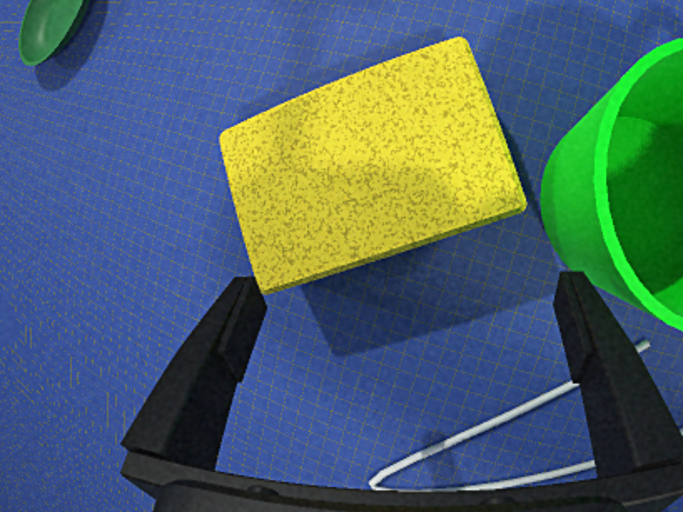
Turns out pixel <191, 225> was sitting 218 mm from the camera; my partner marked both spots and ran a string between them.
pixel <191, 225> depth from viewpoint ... 218 mm.
